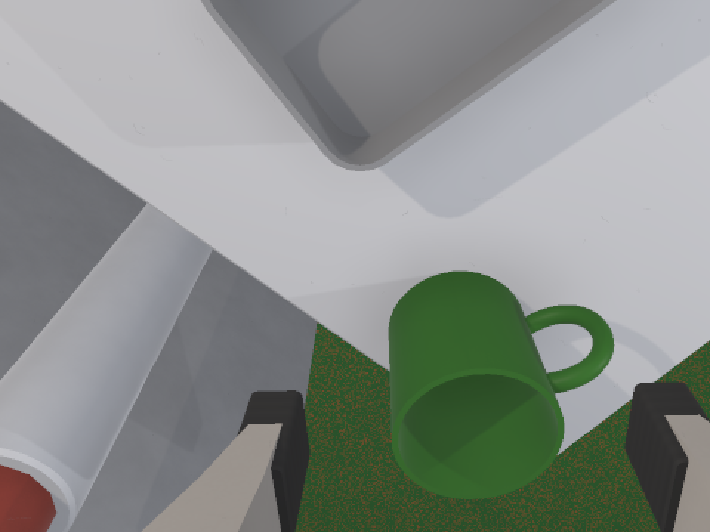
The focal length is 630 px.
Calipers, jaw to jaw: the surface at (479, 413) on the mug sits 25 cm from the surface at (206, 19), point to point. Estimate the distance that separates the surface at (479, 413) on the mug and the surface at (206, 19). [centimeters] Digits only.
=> 25
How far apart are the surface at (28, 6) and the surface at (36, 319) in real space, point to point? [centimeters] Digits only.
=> 45.7
